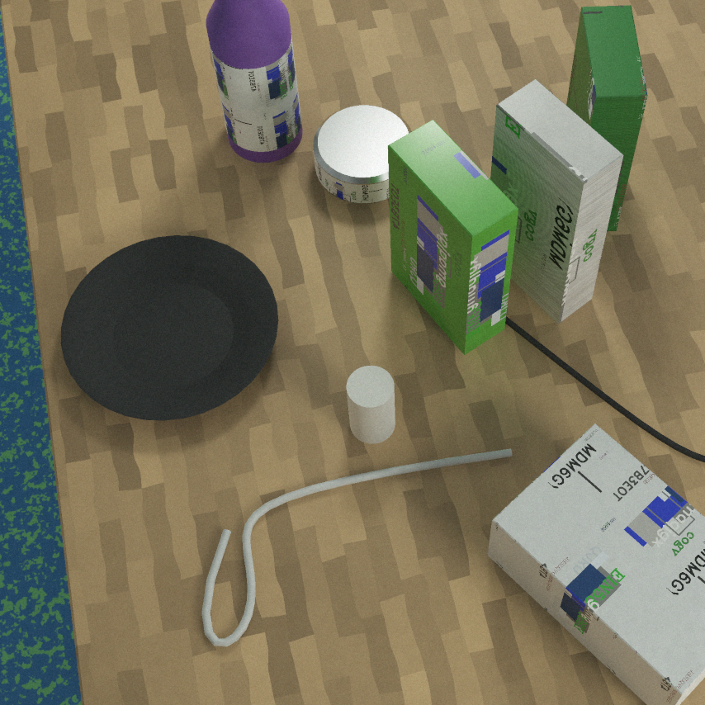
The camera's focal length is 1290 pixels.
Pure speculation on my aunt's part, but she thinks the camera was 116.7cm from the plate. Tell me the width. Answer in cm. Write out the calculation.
Depth ≈ 100.9 cm
Opposite edges: (61, 328), (276, 328)
Size in the image = 276 - 61 = 215 px
Real size = depth × size in the image / focal length = 100.9 × 215 / 1290 = 16.8 cm
